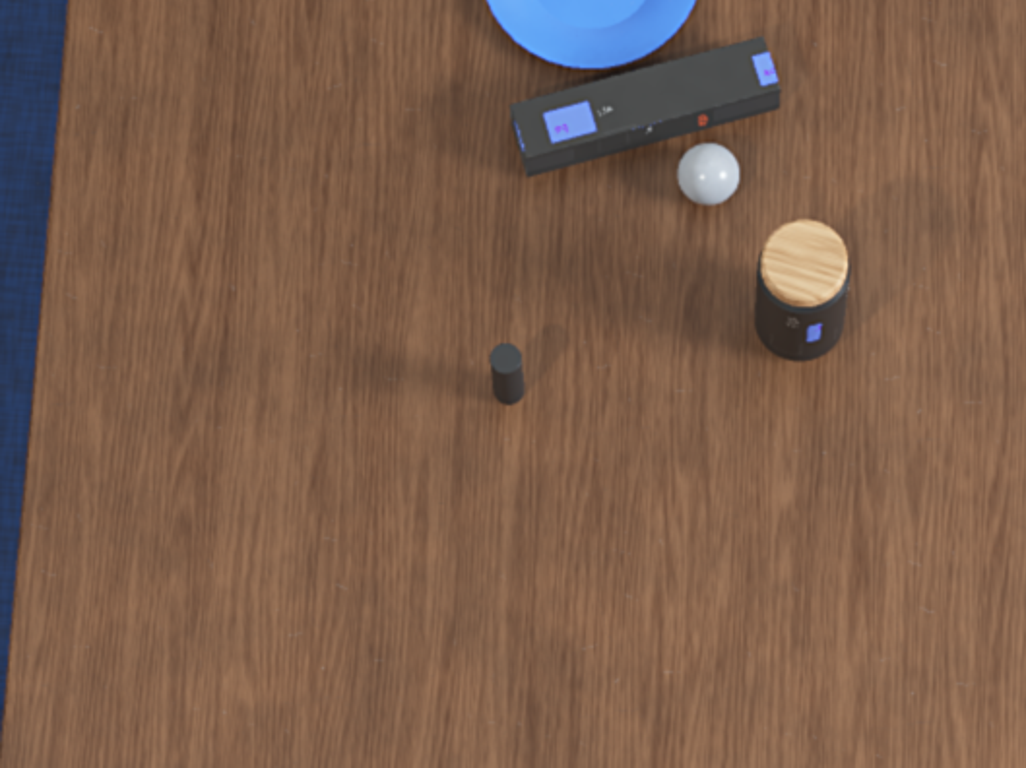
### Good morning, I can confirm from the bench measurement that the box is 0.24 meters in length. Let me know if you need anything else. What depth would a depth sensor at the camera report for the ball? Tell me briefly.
Along the camera's viewing axis, the ball is 4.06 meters out.

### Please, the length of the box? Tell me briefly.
The span of the box along its longest direction is 0.24 meters.

